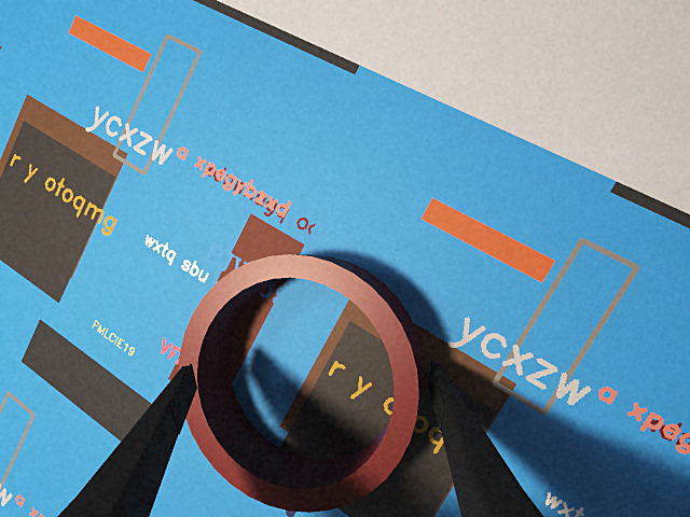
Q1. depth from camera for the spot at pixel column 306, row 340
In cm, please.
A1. 18 cm

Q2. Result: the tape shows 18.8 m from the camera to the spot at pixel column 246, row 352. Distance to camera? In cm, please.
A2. Roughly 18.8 cm. The 18.8 m figure must have the wrong number or unit.

